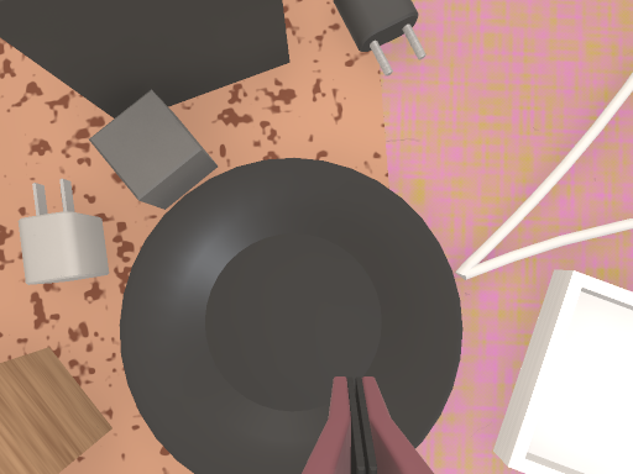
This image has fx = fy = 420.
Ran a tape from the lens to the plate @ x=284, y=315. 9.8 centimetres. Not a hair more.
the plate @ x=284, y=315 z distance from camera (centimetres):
9.8
